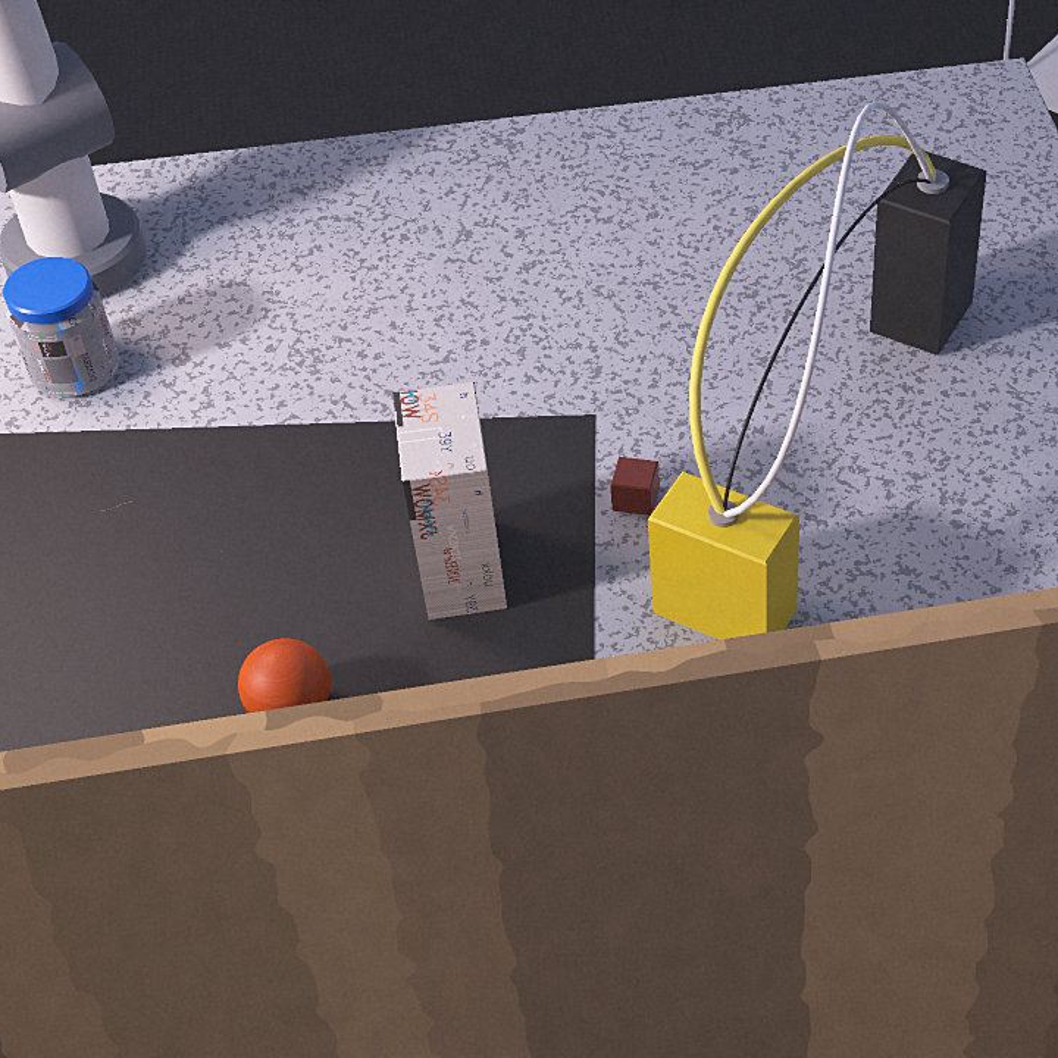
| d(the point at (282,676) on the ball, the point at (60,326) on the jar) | 0.42 m |
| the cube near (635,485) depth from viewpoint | 1.66 m |
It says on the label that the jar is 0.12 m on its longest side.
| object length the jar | 0.12 m |
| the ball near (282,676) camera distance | 1.55 m |
